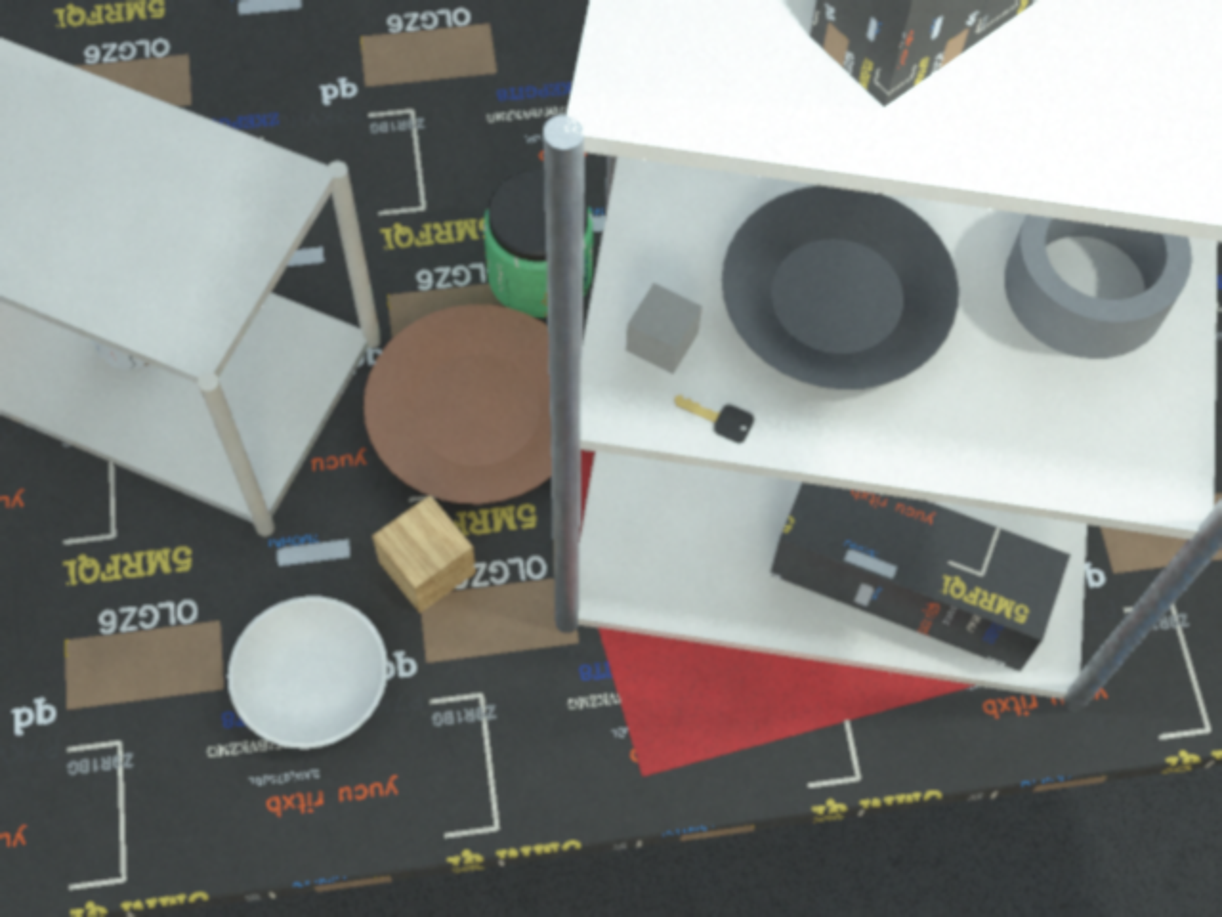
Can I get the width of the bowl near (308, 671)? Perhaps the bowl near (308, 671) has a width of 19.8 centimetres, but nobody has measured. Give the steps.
Depth ≈ 136.8 cm
Edge pixels: (230, 672), (384, 672)
Span in the image = 384 − 230 = 154 px
Focal length ≈ 1800 px
Real span = depth × span in the image / focal length = 136.8 × 154 / 1800 = 11.7 cm
